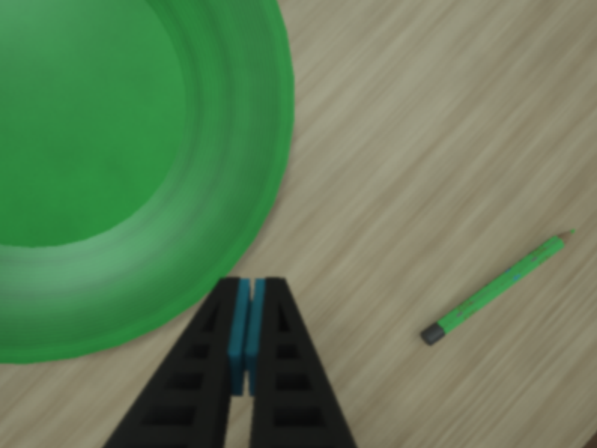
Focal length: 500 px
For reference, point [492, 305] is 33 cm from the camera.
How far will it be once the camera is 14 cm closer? 19 cm
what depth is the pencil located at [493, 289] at ~31.6 cm
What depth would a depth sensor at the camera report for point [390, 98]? ~28 cm
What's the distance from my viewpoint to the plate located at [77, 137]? ~22.8 cm
